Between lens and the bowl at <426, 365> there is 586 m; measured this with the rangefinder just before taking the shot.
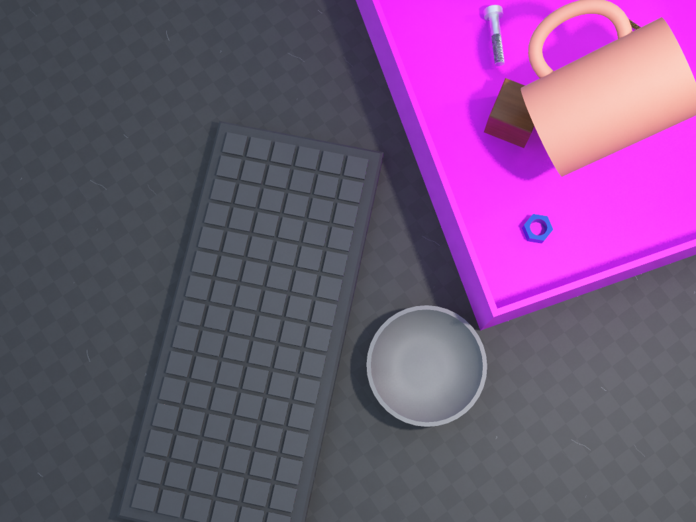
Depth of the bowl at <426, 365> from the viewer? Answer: Roughly 586 millimeters. The 586 m figure must have the wrong number or unit.
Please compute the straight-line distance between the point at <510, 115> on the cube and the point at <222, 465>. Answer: About 329 millimeters
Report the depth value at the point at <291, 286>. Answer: About 593 millimeters
